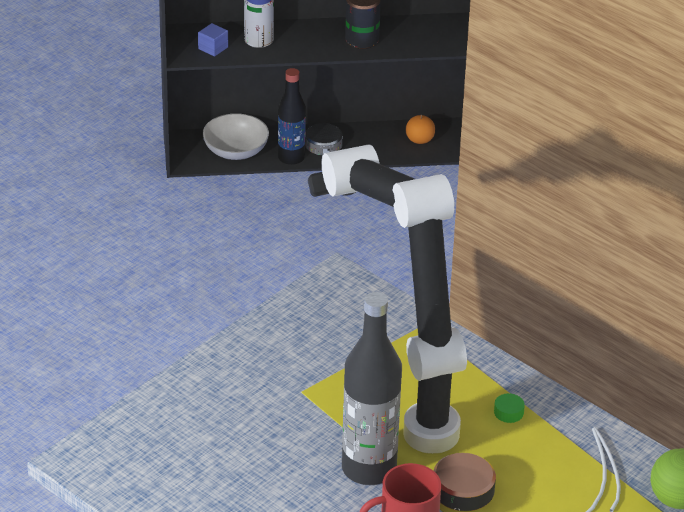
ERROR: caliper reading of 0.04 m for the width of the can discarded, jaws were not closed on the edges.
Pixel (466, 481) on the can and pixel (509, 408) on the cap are 0.18 m apart.
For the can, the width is 0.08 m.
